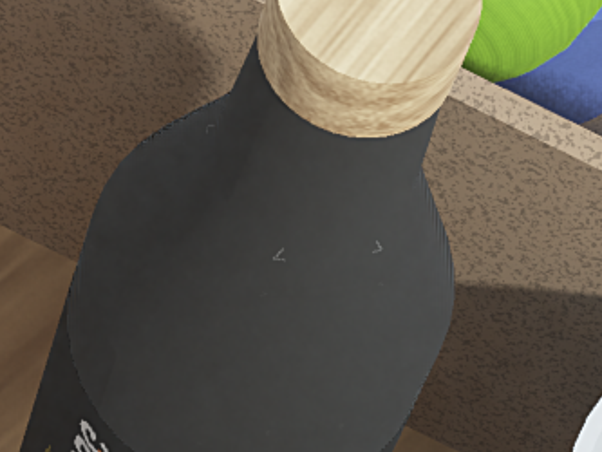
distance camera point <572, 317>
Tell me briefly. Looks like 86.8 cm.
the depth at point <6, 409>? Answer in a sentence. That's 91.7 cm.
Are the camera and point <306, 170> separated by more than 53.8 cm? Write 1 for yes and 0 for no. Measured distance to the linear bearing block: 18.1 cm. 1
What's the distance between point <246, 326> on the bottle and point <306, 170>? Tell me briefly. ~4.1 cm
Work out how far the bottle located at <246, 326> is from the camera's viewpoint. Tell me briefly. Estimated at 75.4 cm.
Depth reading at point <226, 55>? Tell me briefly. Maybe 84.5 cm.
